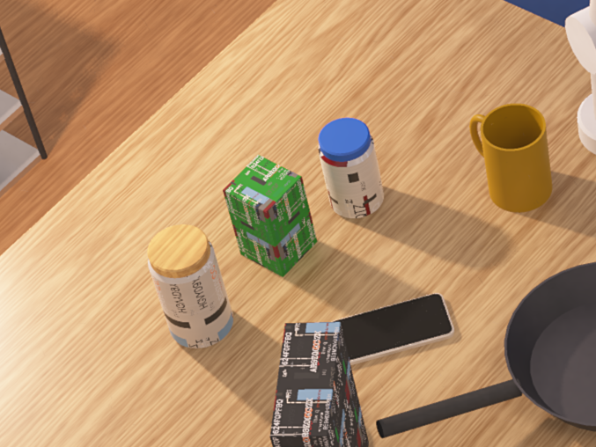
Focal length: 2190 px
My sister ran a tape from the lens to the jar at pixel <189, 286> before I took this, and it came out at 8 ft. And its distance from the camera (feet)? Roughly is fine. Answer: 8
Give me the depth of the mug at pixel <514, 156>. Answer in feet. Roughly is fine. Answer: 8
